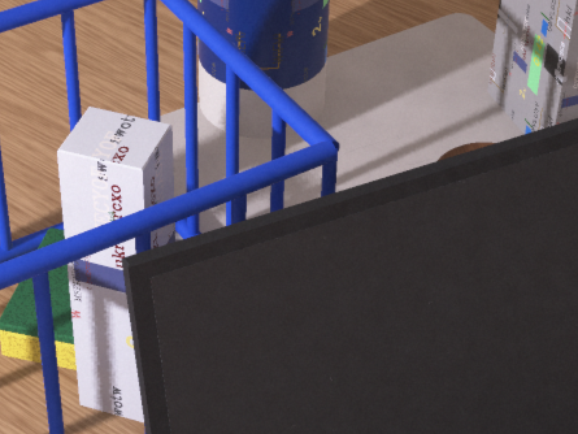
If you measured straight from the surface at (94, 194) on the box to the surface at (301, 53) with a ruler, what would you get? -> about 29.4 cm
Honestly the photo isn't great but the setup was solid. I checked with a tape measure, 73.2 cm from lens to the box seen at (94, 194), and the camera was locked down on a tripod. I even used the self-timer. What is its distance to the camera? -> 73.2 cm
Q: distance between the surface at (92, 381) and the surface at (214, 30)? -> about 20.1 cm
